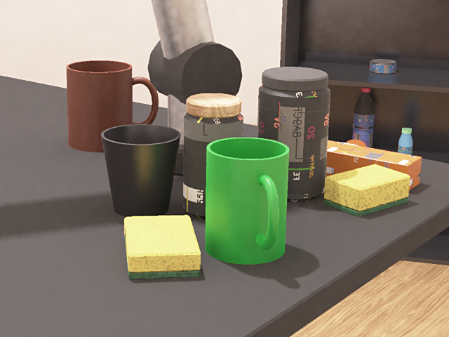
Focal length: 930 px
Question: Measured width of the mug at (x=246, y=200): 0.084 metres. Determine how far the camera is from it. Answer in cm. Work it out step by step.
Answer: Real size ≈ 8.4 cm (given)
Opposite edges: (205, 200), (286, 201)
Size in the image = √((286 − 205)² + (201 − 200)²) = 81 px
Depth = focal length × real size / size in the image = 930 × 8.4 / 81 = 96.4 cm
